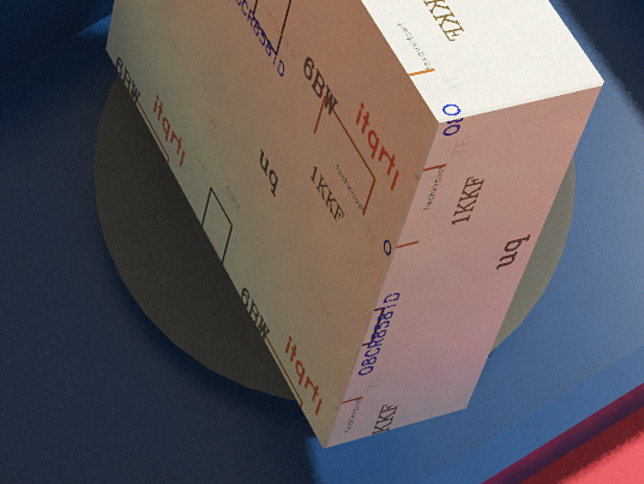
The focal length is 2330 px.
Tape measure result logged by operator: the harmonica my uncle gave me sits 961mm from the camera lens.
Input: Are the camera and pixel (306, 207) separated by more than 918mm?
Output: No.
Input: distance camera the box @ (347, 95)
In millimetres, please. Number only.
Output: 735
